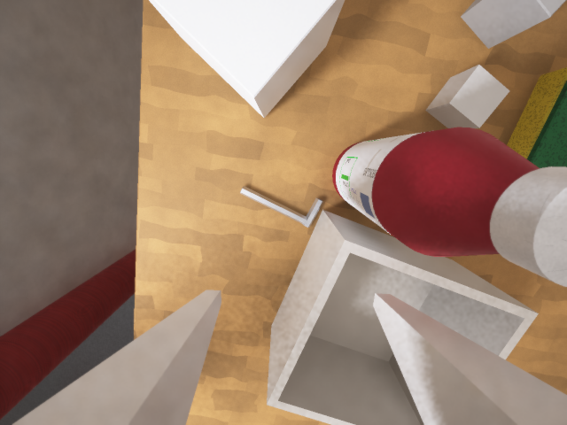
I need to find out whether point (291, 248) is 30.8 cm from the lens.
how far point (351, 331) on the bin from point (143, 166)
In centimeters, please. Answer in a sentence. I get 26.6 cm.
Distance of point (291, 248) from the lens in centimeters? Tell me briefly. Depth: 24.6 cm.
